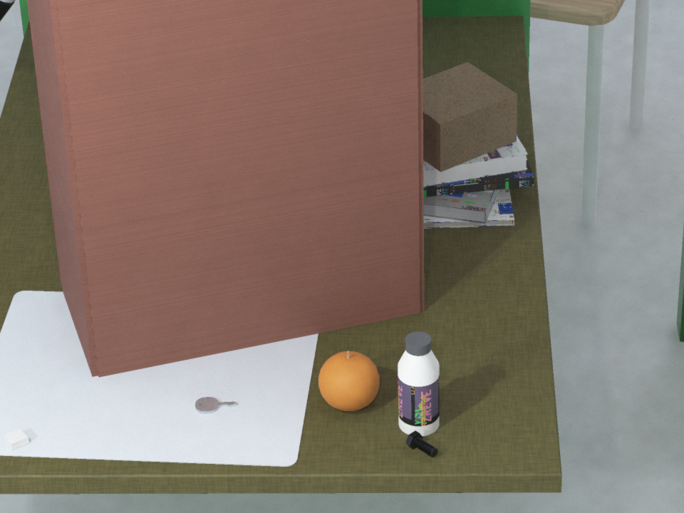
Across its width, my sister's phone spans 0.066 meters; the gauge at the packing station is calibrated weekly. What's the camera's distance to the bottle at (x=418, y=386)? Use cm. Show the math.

Real size ~ 4.7 cm
Endpoints: (398, 383), (439, 383)
Size in the image = 439 - 398 = 41 px
Focal length ~ 2250 px
Depth = focal length * real size / size in the image = 2250 * 4.7 / 41 = 257.9 cm
